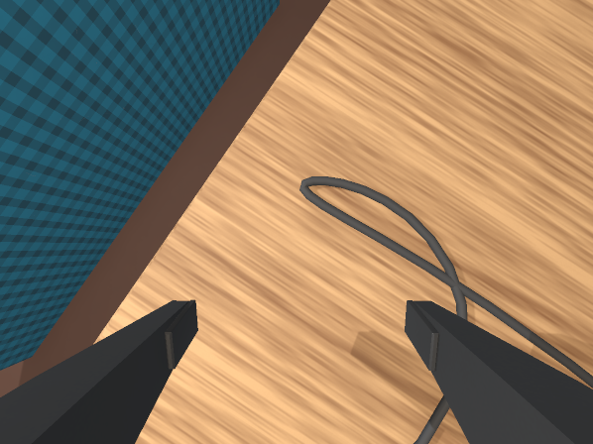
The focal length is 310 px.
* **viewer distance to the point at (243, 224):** 16.2 centimeters.
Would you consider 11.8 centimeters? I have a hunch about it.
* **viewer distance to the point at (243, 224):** 16.2 centimeters.
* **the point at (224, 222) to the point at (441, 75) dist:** 14.2 centimeters.
